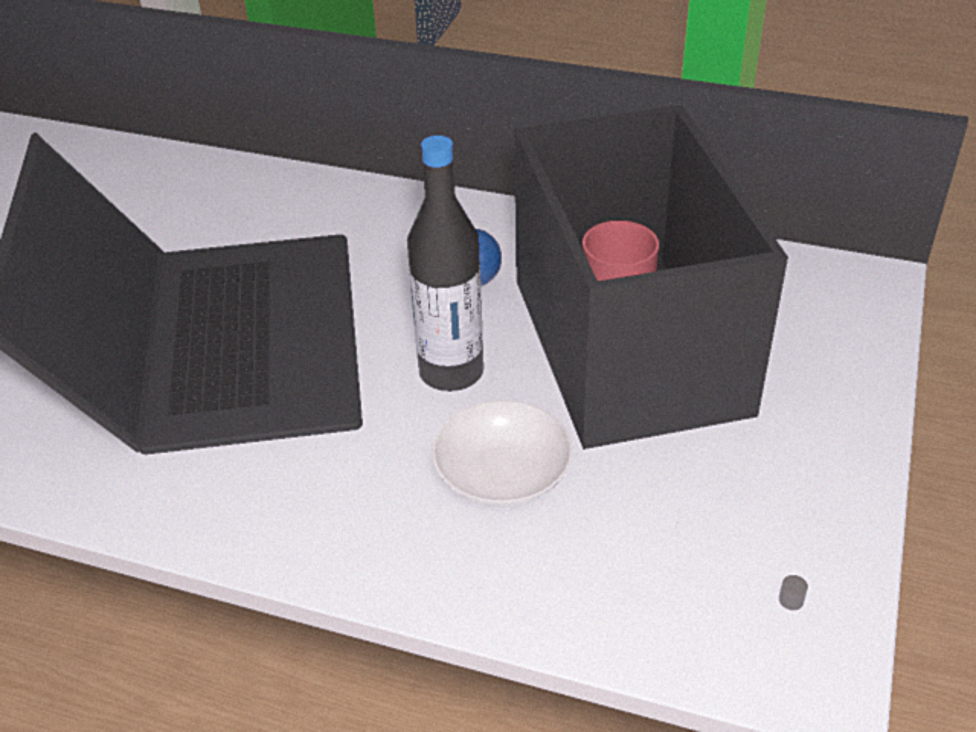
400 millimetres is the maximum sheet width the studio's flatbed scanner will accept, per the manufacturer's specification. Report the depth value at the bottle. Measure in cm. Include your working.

Real span ≈ 7.4 cm
Endpoints: (409, 266), (478, 261)
Apparent span = sqrt((478 - 409)^2 + (266 - 261)^2) = 69 px
Focal length ≈ 1150 px
Depth = focal length * real span / apparent span = 1150 * 7.4 / 69 = 123.3 cm
